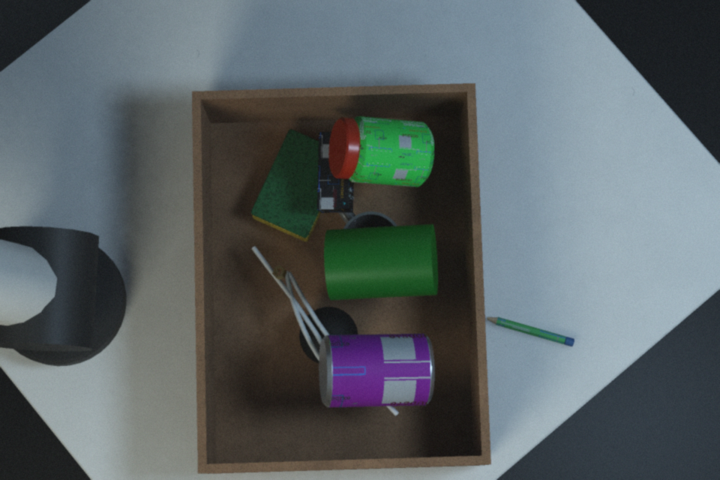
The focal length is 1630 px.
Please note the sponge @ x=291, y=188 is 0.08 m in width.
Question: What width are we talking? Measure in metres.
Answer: 0.08 m.

